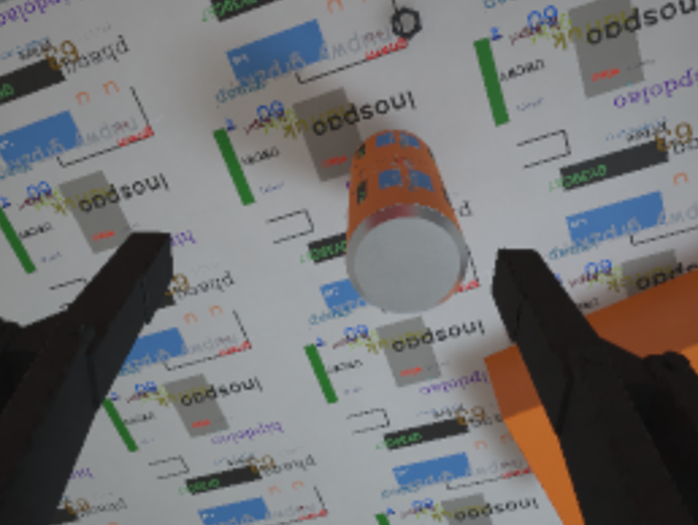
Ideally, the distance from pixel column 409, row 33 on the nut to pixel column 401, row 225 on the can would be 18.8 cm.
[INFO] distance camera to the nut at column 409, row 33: 33.4 cm.
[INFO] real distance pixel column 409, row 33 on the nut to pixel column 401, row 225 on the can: 14.2 cm.
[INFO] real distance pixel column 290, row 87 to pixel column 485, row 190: 13.9 cm.
